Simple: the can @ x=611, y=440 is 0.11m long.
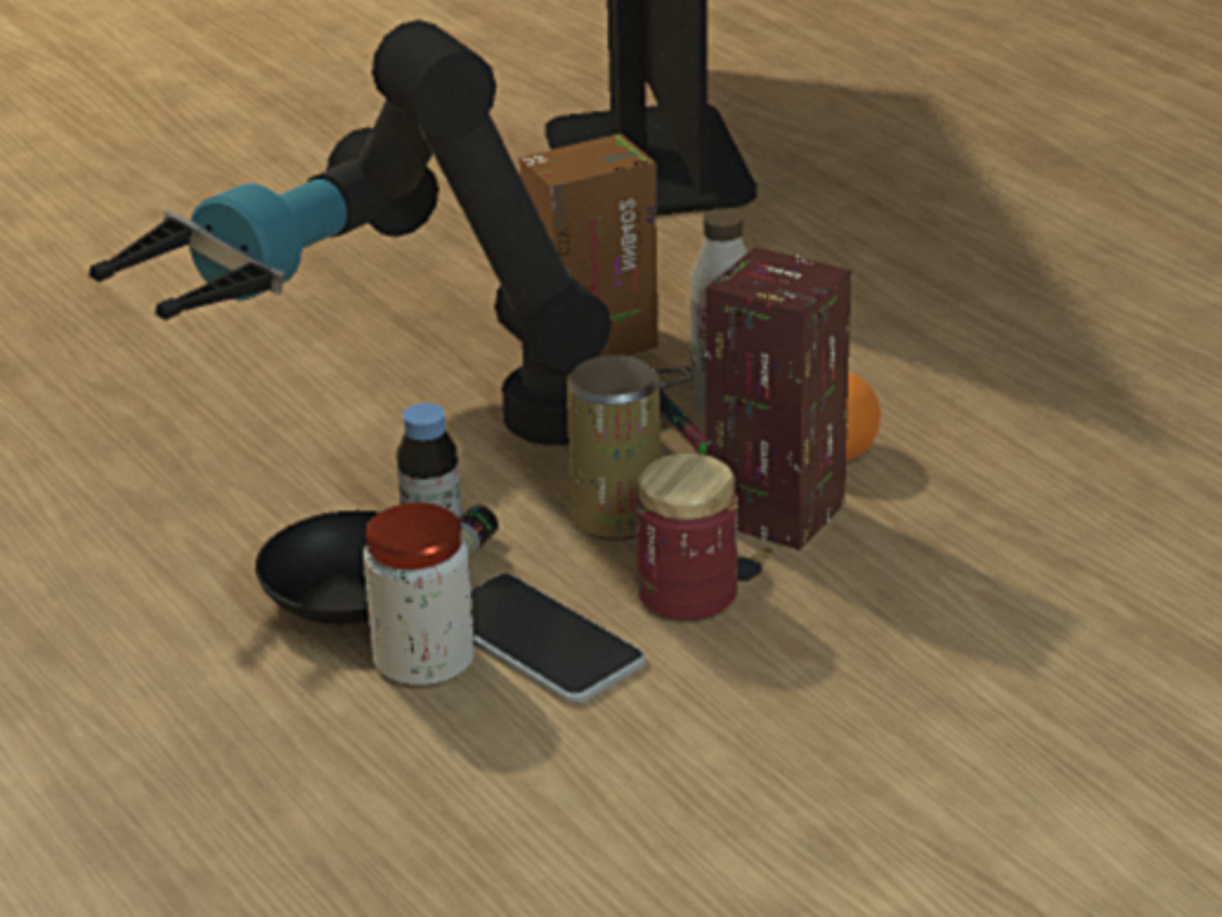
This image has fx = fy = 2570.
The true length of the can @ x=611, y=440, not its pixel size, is 0.11m.
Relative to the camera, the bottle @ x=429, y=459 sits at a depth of 1.51m.
